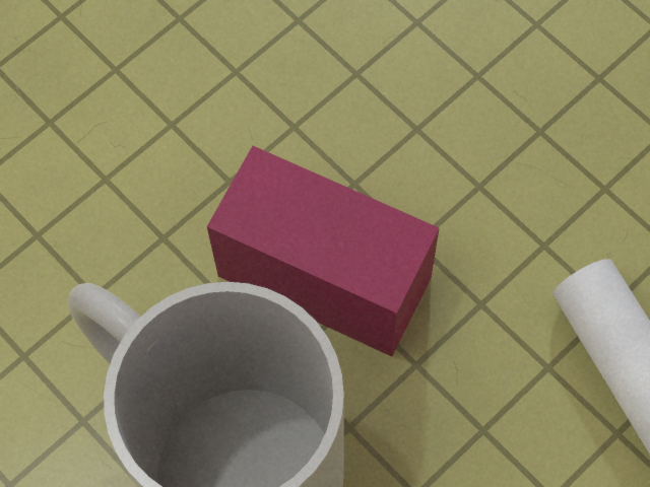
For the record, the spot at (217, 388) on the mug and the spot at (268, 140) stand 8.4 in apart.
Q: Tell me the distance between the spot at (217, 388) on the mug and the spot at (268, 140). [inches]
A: Straight line: 8.4 in.
